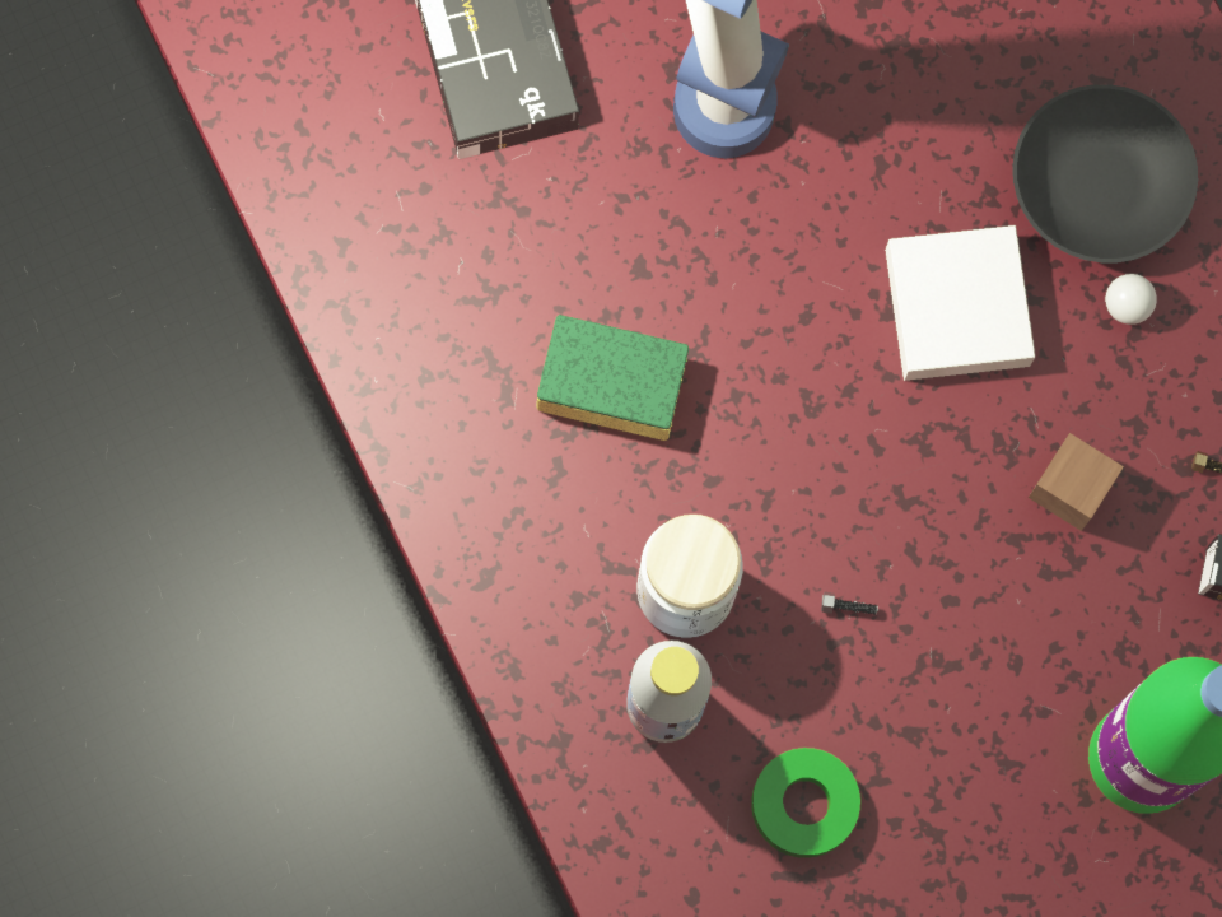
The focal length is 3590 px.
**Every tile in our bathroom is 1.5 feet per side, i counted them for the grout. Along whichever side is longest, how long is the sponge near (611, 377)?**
Approximately 0.3 feet

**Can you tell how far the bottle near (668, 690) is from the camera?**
Approximately 7.5 feet

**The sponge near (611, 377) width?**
Approximately 0.2 feet

